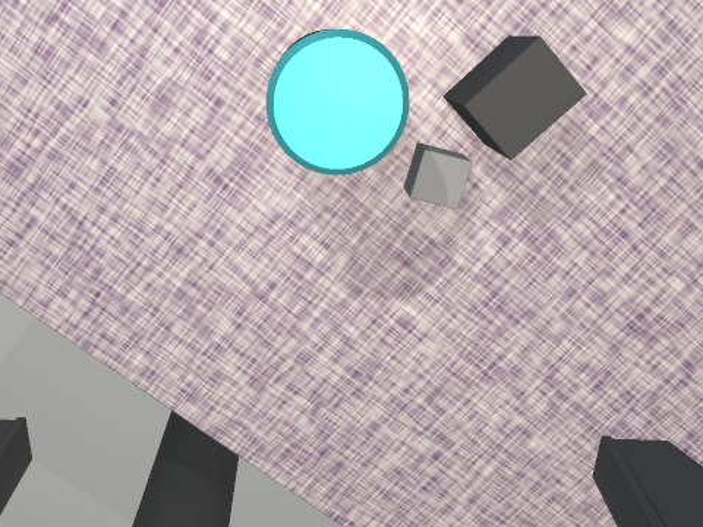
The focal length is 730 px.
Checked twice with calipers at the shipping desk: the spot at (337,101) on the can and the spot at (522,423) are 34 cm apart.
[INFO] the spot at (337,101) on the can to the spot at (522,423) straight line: 34 cm
